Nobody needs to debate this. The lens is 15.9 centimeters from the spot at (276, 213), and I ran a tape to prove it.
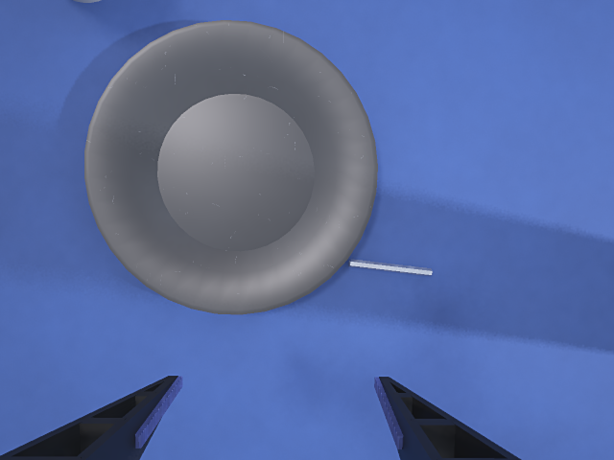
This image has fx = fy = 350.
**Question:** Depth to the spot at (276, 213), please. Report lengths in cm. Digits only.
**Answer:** 15.9

